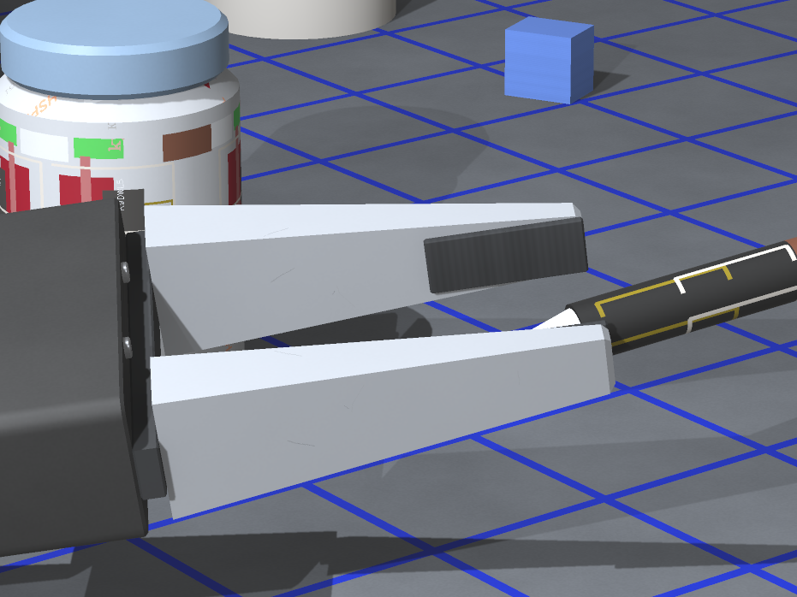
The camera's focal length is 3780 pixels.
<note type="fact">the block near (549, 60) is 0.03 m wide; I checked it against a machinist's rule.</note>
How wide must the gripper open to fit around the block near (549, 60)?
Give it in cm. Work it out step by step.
Real size = 3.0 cm (from the question)
Answer: 3.0 cm
